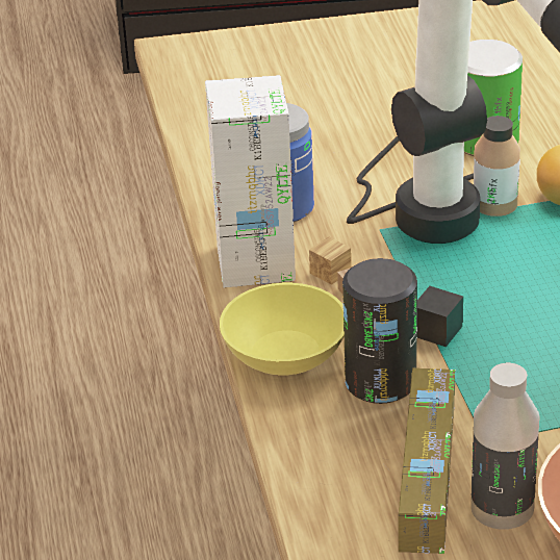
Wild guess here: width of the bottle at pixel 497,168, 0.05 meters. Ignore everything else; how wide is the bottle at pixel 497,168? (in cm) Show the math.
Depth ~ 192.4 cm
Edge pixels: (474, 166), (518, 166)
Span in the image = 518 - 474 = 44 px
Focal length ~ 1870 px
Real span = depth * span in the image / focal length = 192.4 * 44 / 1870 = 4.5 cm
